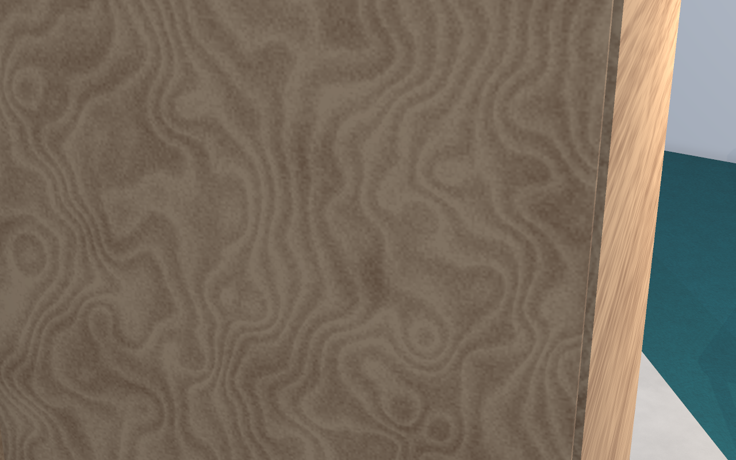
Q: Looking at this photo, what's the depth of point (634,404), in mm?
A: About 910 millimetres.
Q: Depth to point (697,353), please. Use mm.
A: About 2772 millimetres.
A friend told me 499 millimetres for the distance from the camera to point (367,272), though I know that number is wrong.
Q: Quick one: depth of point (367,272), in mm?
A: About 468 millimetres.
